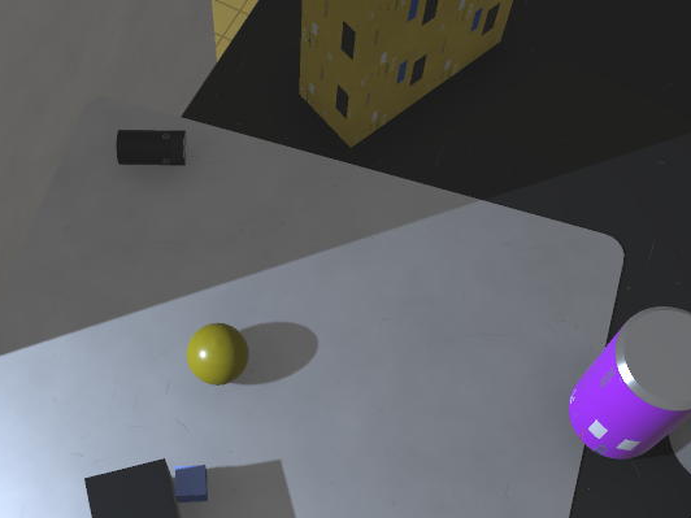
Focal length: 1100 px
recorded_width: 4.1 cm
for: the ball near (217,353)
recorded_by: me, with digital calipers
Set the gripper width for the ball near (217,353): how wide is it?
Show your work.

Actual size ≈ 4.1 cm, as given
No estimate is needed, so the answer is 4.1 cm.
